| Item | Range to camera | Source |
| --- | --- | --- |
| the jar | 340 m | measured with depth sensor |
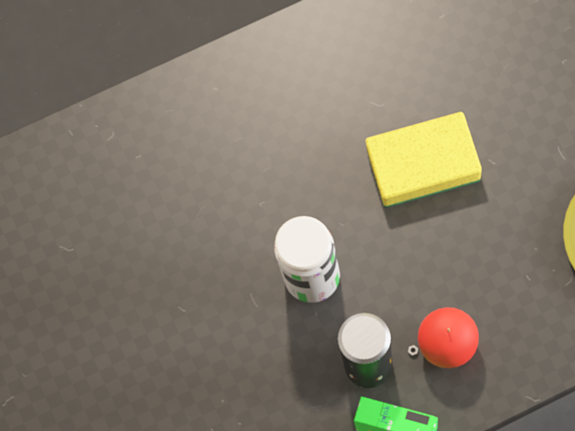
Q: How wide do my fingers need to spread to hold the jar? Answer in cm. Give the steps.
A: 340 m can't be right, so I'll go by the picture.
Depth: about 156.3 cm
Opposite edges: (280, 268), (334, 250)
Span in the image = sqrt((334 - 280)^2 + (268 - 250)^2) = 57 px
Focal length: about 1500 px
Actual span = depth * span in the image / focal length = 156.3 * 57 / 1500 = 5.9 cm
